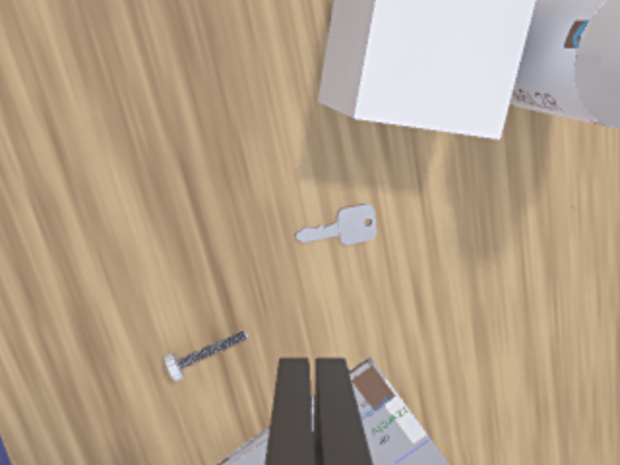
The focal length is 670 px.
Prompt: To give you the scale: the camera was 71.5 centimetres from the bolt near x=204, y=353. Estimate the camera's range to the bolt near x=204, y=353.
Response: Measured from the camera, the bolt near x=204, y=353 is 71.5 centimetres away.

